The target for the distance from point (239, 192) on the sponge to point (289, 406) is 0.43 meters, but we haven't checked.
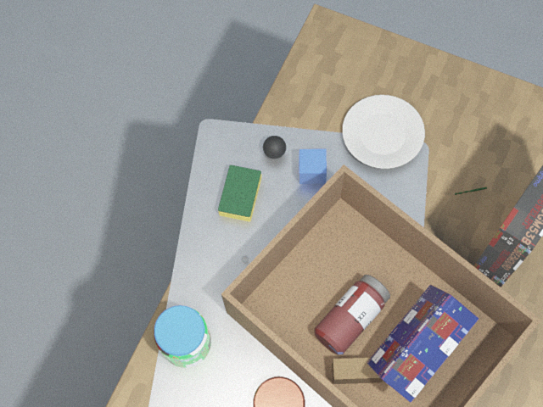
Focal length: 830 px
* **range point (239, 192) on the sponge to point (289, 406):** 0.38 meters
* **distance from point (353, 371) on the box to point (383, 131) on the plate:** 0.46 meters
